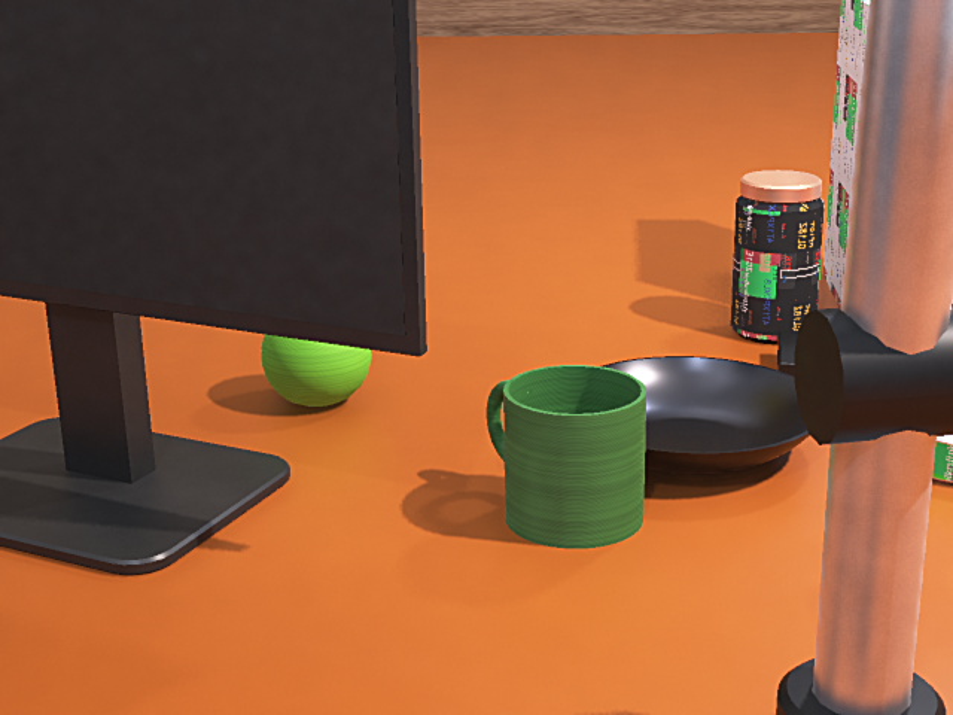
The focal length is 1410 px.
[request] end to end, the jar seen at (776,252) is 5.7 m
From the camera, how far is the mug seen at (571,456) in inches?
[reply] 32.4 inches
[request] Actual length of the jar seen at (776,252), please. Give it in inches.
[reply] About 5.7 inches, going by the photo. Is 5.7 m a typo?
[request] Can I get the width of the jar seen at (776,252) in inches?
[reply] 2.7 inches
